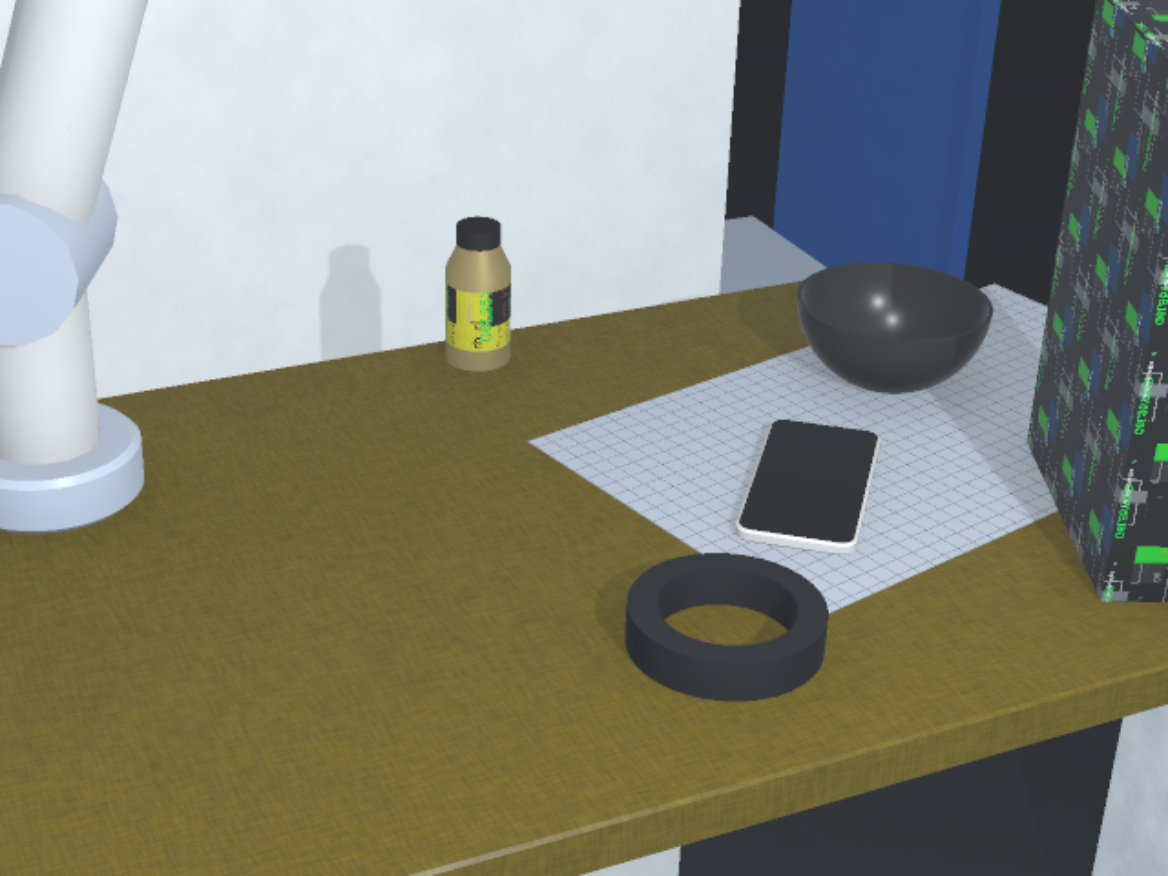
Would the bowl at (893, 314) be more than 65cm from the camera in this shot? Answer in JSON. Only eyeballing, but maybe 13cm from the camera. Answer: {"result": true}
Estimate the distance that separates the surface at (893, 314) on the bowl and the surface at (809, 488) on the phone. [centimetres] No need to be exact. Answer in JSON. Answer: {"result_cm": 24}
